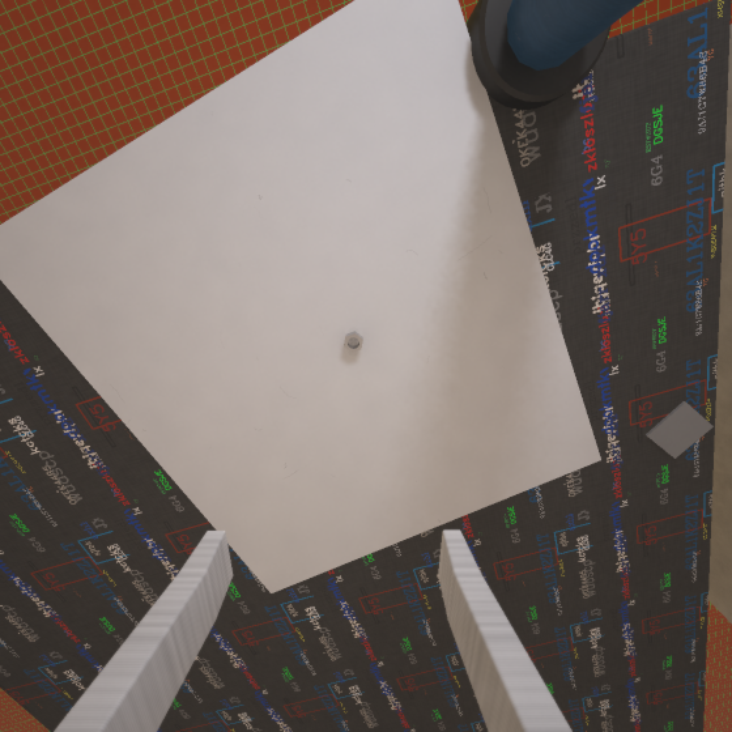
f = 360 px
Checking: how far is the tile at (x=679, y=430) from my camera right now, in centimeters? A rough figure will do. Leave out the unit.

38

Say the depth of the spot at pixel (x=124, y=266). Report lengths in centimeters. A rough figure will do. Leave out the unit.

30

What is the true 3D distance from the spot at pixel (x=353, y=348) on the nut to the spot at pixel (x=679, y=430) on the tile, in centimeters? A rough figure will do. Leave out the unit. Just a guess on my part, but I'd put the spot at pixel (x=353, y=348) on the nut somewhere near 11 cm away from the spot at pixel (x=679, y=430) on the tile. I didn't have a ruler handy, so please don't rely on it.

35

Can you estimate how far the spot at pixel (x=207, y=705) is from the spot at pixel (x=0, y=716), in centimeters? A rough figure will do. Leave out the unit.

219

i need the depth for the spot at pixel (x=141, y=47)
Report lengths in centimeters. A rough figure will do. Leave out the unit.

82

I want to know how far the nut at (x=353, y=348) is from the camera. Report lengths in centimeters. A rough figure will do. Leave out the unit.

33

